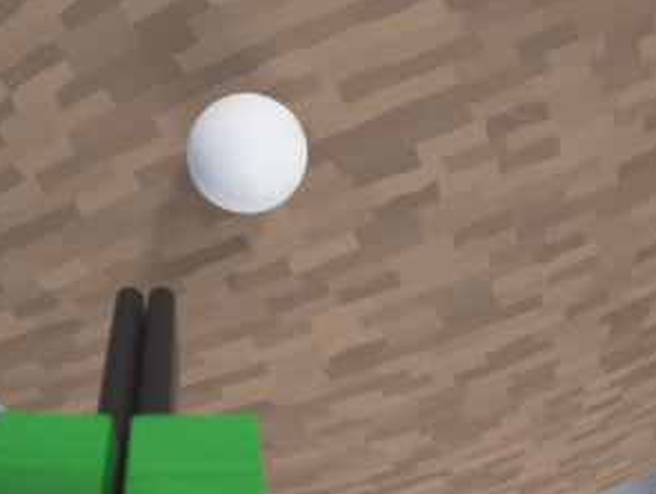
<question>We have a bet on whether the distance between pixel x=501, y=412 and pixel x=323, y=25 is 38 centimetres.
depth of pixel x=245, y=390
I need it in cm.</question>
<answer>25.8</answer>
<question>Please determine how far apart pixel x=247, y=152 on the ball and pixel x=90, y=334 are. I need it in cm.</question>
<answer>13.6</answer>
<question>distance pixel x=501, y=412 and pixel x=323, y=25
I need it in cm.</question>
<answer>22.9</answer>
